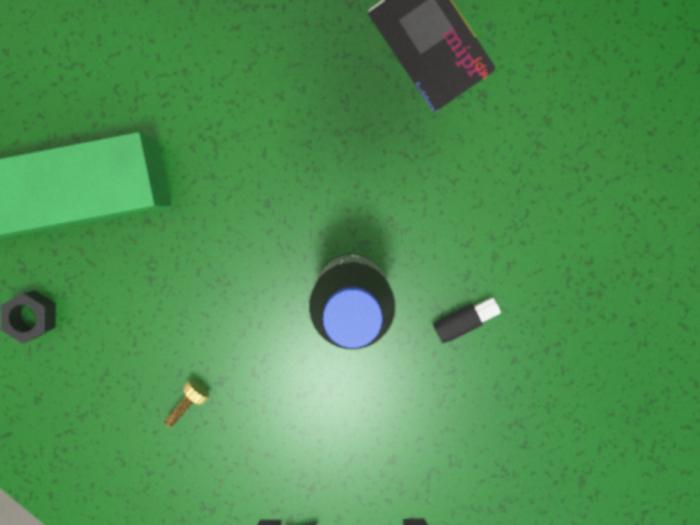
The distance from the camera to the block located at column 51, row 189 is 15.4 in.
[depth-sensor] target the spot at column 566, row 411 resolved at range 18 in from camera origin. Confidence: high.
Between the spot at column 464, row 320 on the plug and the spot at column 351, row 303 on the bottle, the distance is 5.9 in.
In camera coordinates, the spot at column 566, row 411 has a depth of 18 in.
